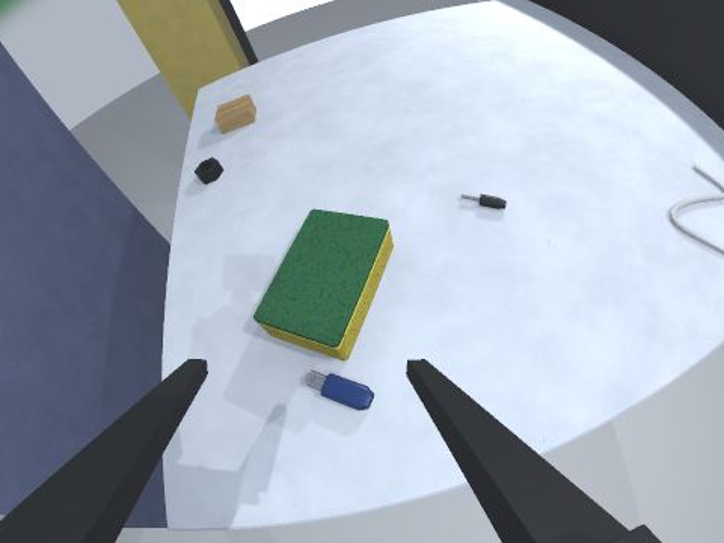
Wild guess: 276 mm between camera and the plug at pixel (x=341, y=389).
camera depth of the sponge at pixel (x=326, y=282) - 270 mm
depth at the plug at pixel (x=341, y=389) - 245 mm
